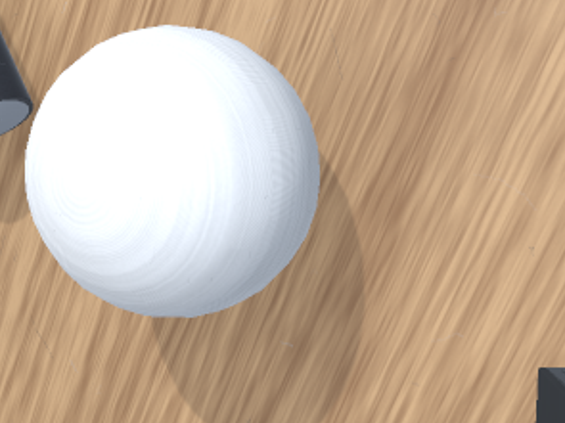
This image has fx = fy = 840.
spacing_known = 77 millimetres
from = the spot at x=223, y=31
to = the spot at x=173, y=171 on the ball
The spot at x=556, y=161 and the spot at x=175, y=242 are 91 millimetres apart.
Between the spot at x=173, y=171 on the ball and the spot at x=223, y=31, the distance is 77 millimetres.
